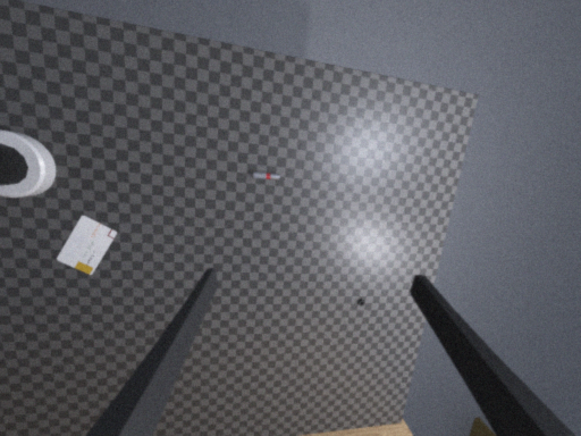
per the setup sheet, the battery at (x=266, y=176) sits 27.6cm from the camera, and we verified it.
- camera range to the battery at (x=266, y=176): 27.6cm.
